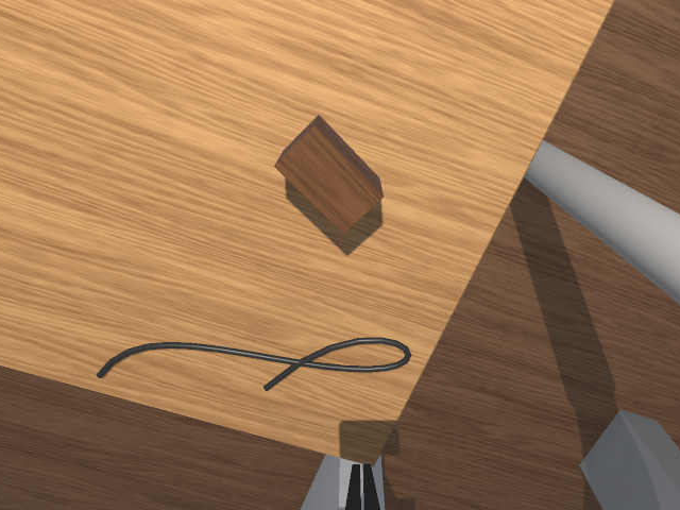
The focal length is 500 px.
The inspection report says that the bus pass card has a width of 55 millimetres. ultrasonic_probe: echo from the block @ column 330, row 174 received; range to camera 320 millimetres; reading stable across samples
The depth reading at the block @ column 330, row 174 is 320 millimetres.
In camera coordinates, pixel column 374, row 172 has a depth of 367 millimetres.
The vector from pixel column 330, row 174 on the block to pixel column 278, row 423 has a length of 260 millimetres.
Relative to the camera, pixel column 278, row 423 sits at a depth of 466 millimetres.
